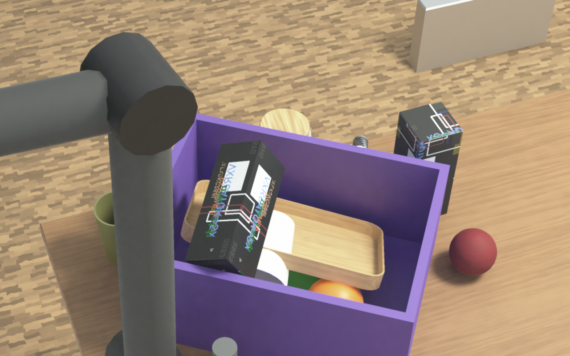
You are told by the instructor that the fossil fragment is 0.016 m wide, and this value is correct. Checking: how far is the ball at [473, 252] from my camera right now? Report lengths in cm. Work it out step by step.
Physical size ≈ 7.1 cm
Opposite edges: (449, 252), (496, 252)
Size in the image = 496 − 449 = 47 px
Focal length ≈ 1140 px
Distance = focal length × physical size ÷ size in the image = 1140 × 7.1 ÷ 47 = 172.2 cm
